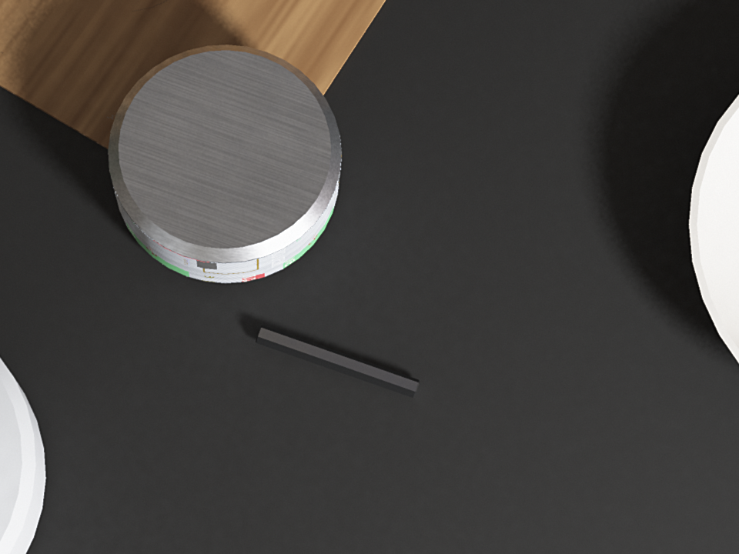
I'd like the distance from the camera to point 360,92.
65.5 cm.
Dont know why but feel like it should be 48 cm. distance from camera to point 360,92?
65.5 cm.
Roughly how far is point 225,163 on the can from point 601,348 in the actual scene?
15.9 cm.
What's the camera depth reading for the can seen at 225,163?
60.5 cm.
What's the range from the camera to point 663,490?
61.8 cm.
